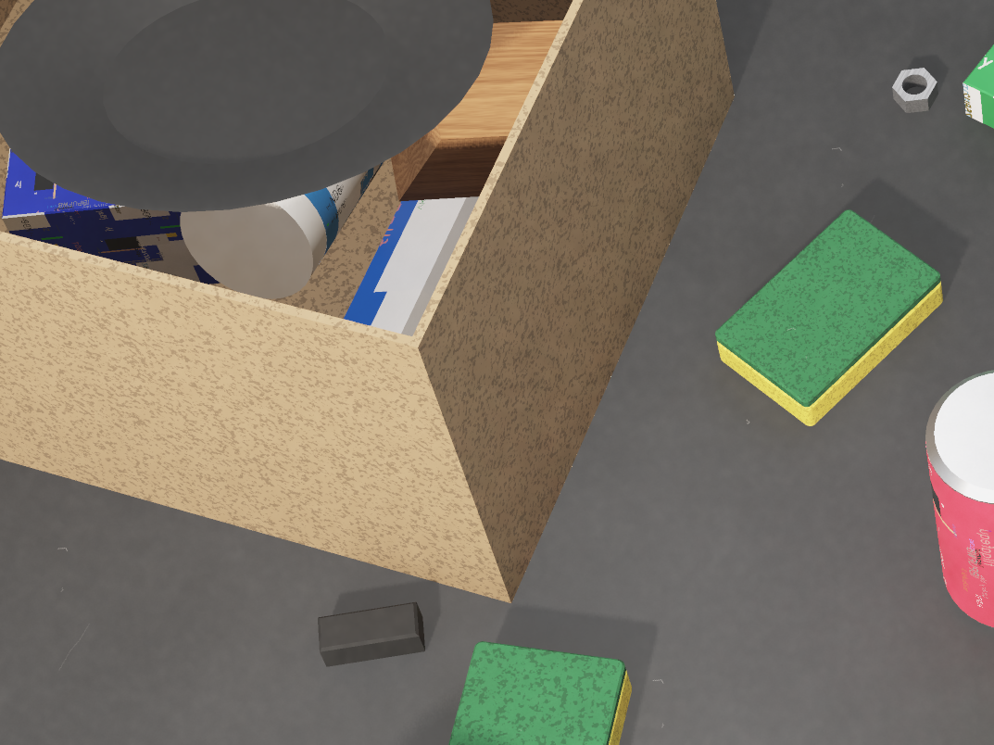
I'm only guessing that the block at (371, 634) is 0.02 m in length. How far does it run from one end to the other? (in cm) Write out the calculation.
Depth ≈ 150.3 cm
Edge pixels: (319, 642), (422, 626)
Size in pixels = √((422 − 319)² + (642 − 626)²) = 104 px
Focal length ≈ 3300 px
Actual size = depth × size in pixels ÷ focal length = 150.3 × 104 ÷ 3300 = 4.7 cm
